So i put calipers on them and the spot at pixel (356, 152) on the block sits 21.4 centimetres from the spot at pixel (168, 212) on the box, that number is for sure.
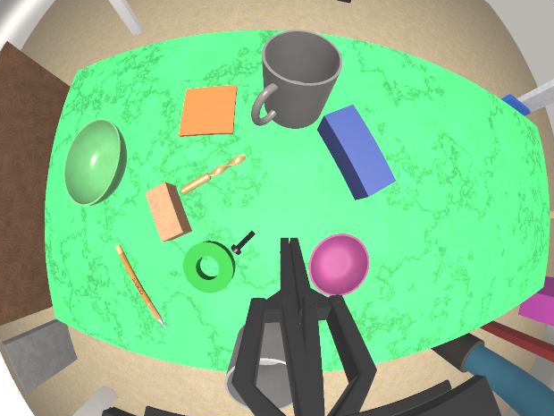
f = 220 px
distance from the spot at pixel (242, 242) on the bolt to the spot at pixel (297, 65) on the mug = 22.3 centimetres
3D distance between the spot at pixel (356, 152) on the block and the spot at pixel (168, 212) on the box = 21.4 centimetres
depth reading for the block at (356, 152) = 21.8 centimetres
